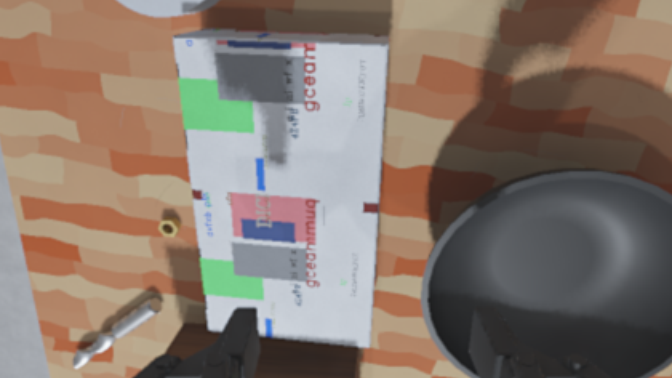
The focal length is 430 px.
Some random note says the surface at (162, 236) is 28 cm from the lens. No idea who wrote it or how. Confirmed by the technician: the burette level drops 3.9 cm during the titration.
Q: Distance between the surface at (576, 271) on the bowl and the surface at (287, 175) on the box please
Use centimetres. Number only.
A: 15.1
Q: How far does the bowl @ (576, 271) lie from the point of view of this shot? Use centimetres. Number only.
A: 21.5
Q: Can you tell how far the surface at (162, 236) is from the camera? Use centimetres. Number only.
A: 24.6
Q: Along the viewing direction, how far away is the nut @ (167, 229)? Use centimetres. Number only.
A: 24.1
